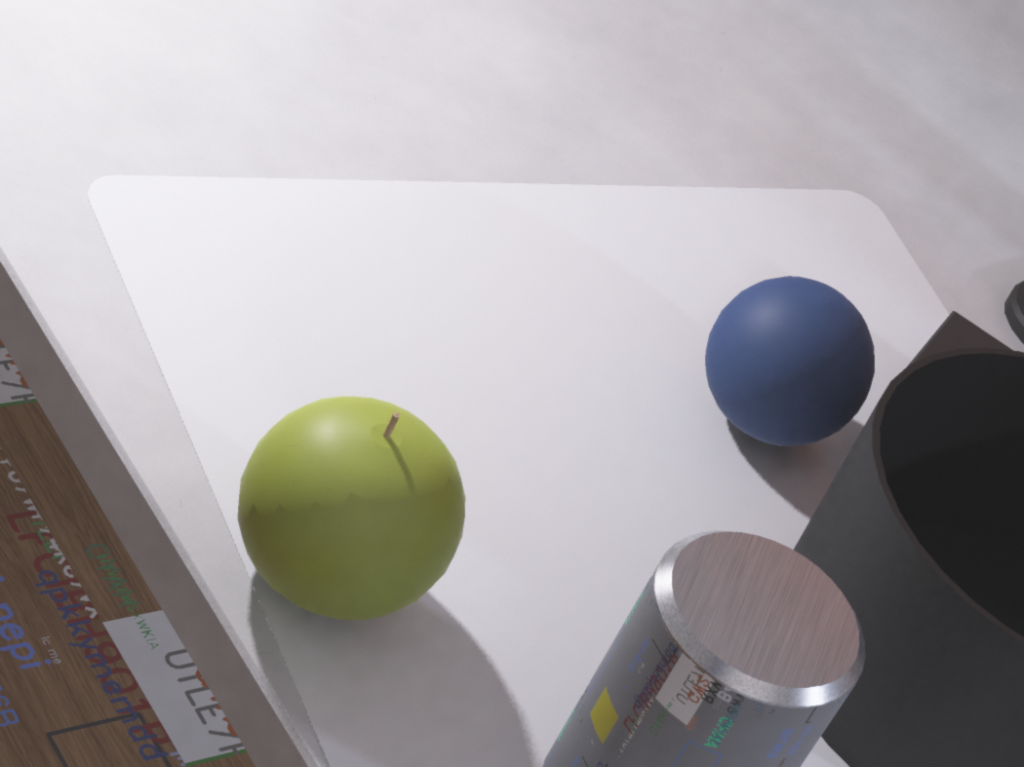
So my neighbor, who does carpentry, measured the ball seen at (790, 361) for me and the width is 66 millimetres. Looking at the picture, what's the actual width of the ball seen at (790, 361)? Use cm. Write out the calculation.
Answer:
Real size = 6.6 cm (from the question)
Answer: 6.6 cm
